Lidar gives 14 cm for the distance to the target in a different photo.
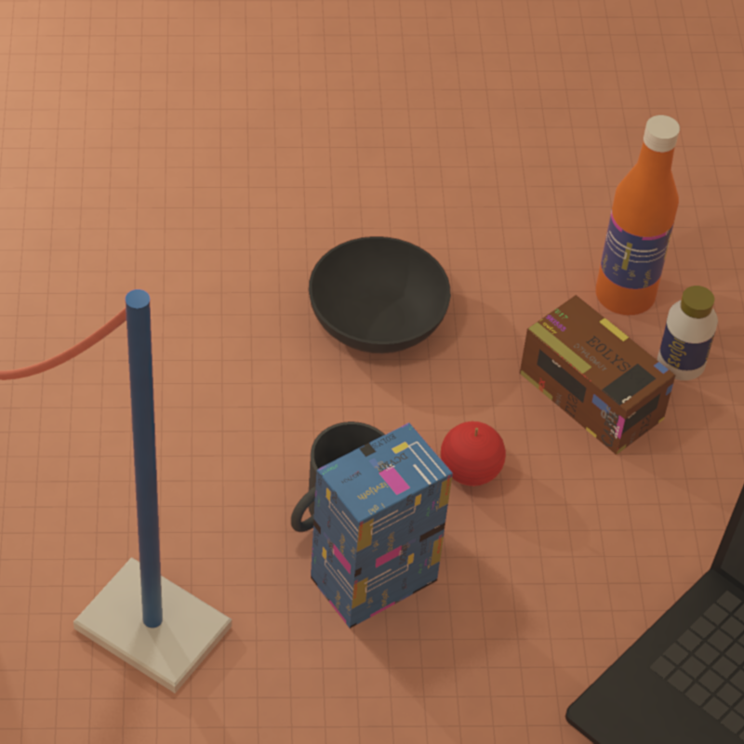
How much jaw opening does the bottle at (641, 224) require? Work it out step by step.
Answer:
Distance from the camera ≈ 202.3 cm
Endpoints: (612, 208), (673, 222)
Apparent span = √((673 − 612)² + (222 − 208)²) = 63 px
Focal length ≈ 2150 px
Actual span = distance from the camera × apparent span ÷ focal length = 202.3 × 63 ÷ 2150 = 5.9 cm
